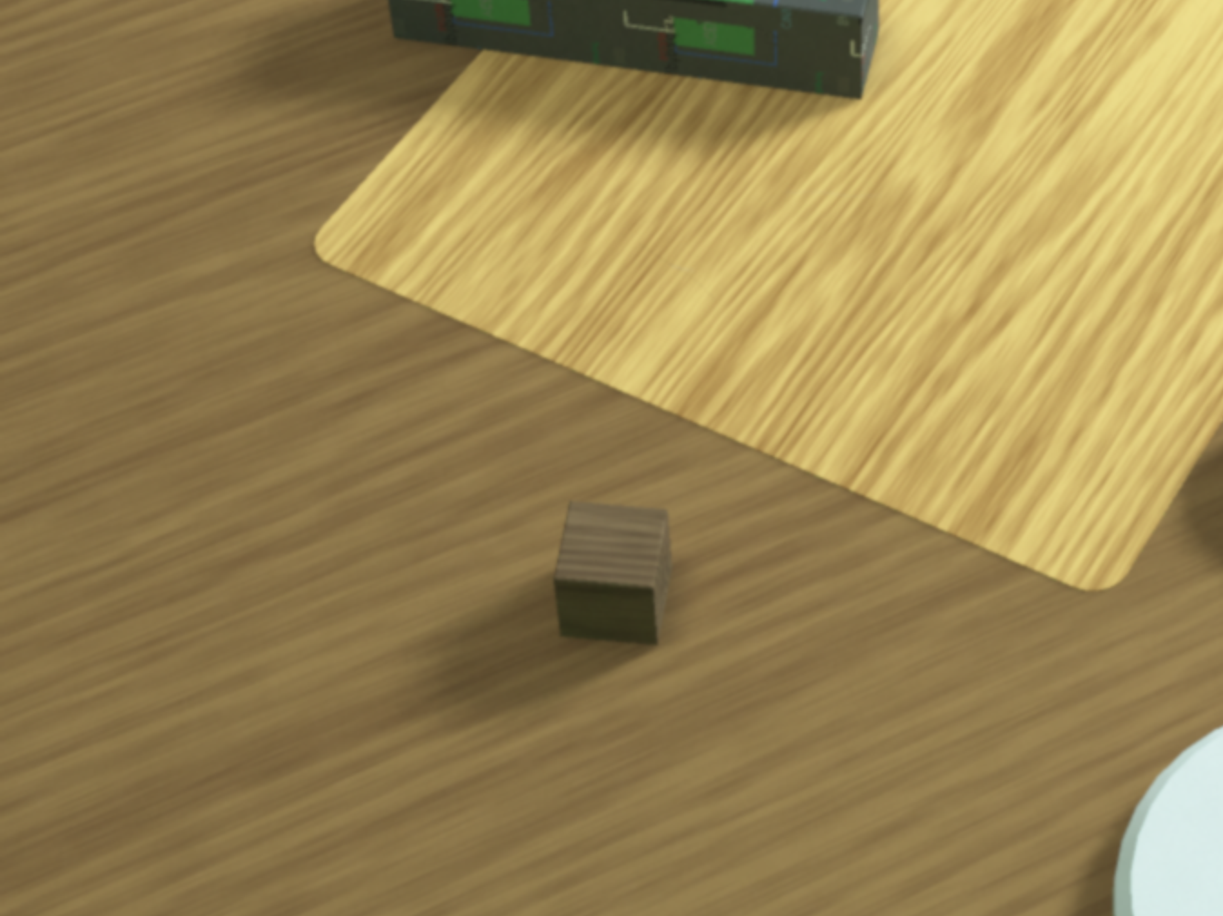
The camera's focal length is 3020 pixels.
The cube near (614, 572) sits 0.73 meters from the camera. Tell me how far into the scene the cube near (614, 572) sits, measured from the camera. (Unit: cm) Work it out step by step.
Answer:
Distance ≈ 73.0 cm (from the question)
No estimate is needed, so the answer is 73.0 cm.
